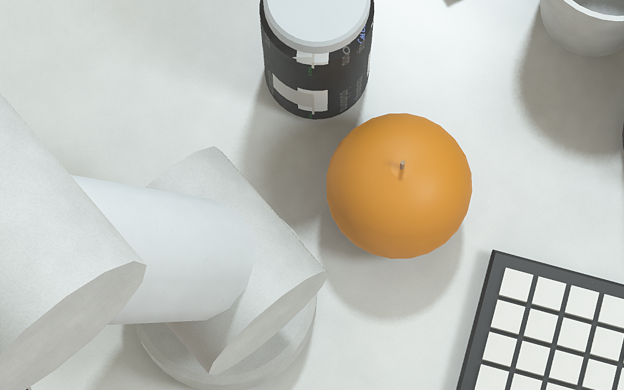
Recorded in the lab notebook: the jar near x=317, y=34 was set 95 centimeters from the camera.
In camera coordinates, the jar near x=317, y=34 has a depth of 95 centimeters.
